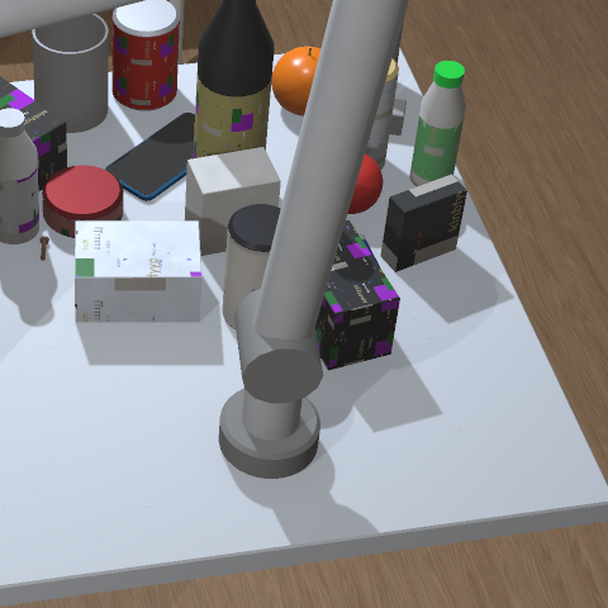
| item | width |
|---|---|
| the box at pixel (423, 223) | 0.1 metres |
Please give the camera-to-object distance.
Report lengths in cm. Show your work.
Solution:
Actual size ≈ 10.0 cm (as stated)
Edges: (384, 237), (463, 208)
Size in pixels = √((463 − 384)² + (237 − 208)²) = 84 px
Focal length ≈ 1780 px
Distance from the camera = focal length × actual size ÷ size in pixels = 1780 × 10.0 ÷ 84 = 211.9 cm
